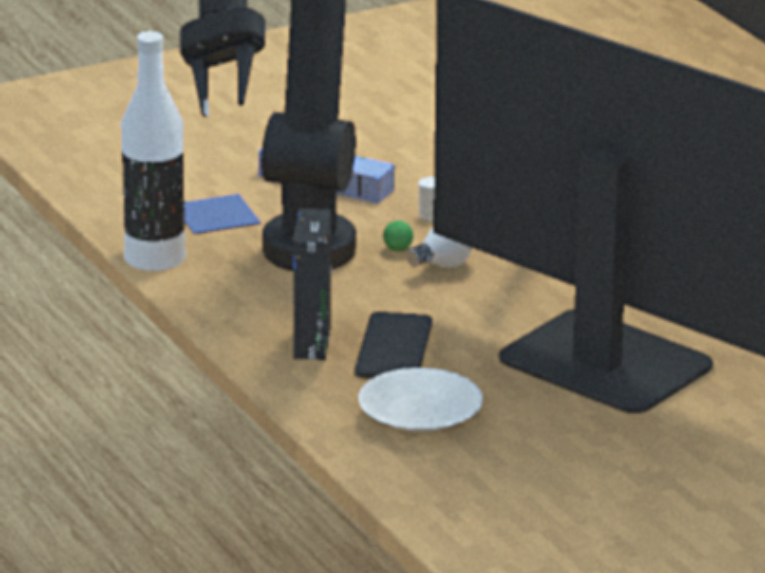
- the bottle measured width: 0.07 m.
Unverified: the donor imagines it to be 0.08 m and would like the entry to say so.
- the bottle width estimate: 0.07 m.
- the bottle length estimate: 0.31 m.
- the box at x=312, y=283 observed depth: 4.28 m.
